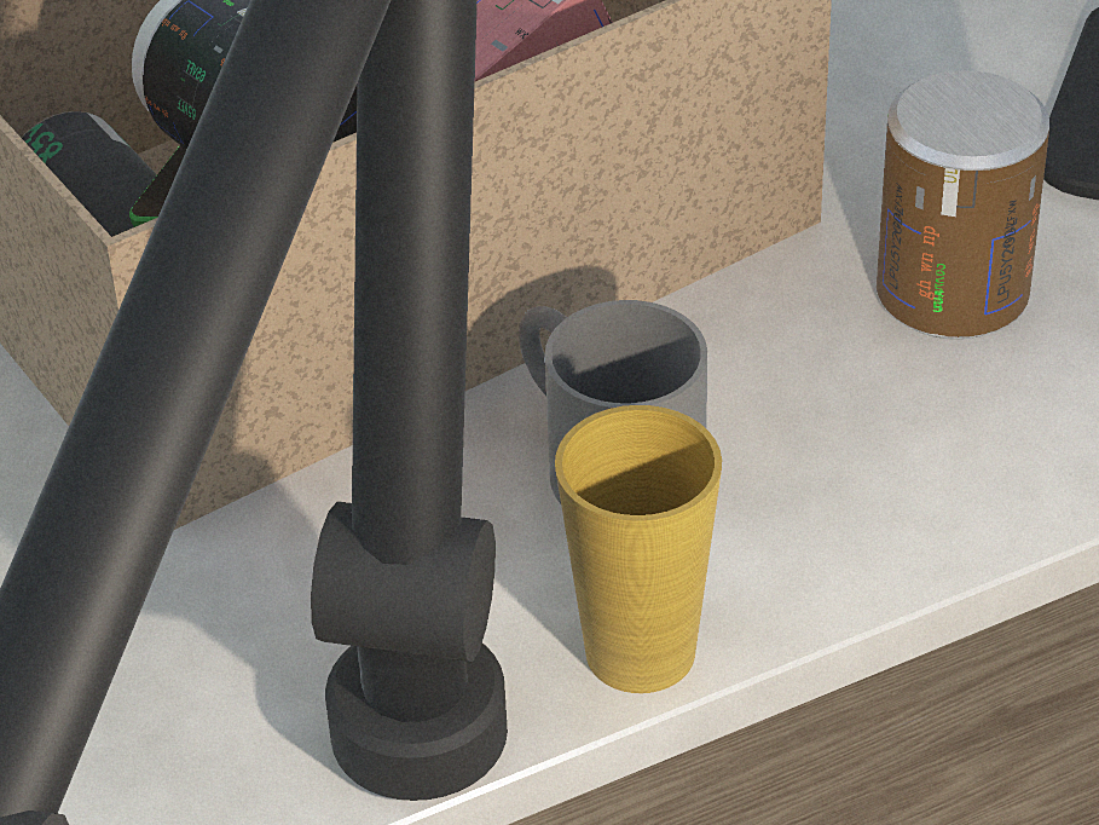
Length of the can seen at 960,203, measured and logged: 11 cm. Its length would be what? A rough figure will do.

From what you told me, 11 cm.

